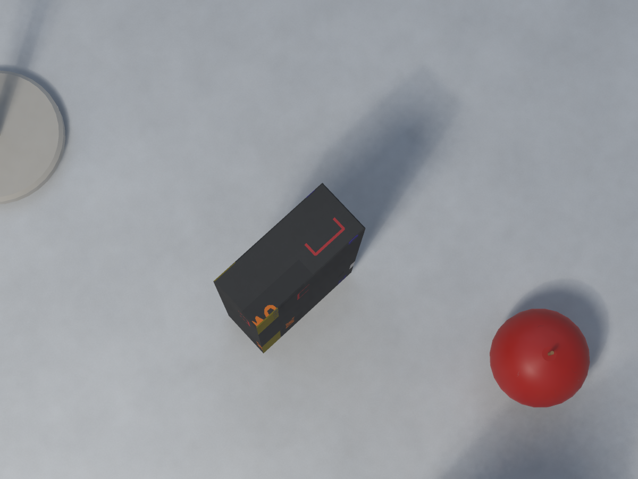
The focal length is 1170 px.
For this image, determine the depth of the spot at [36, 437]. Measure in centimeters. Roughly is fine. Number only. 89
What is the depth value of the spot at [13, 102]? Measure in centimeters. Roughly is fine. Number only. 92
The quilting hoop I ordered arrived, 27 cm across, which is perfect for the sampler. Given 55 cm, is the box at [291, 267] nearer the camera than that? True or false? false
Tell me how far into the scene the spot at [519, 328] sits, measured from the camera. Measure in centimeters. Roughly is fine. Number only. 85
